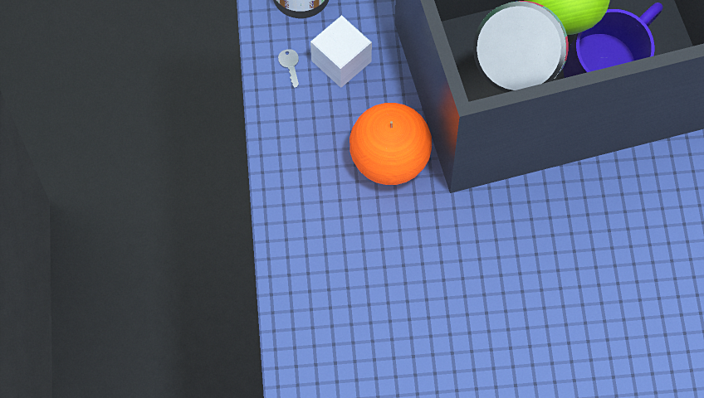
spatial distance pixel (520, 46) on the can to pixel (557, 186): 0.19 meters
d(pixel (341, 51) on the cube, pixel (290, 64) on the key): 0.07 meters
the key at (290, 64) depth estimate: 1.66 meters
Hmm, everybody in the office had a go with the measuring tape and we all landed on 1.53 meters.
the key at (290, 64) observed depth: 1.53 meters
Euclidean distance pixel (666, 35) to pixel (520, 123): 0.24 meters
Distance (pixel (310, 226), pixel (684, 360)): 0.35 meters
